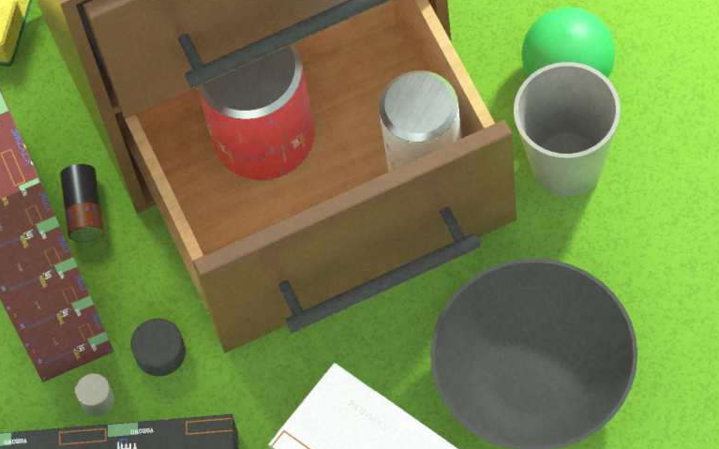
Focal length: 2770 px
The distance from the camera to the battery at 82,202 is 1.98 m.
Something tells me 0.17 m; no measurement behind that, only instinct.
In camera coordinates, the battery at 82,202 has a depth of 1.98 m.
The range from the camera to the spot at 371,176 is 1.98 m.
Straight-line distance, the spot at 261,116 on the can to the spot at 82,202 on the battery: 0.17 m.
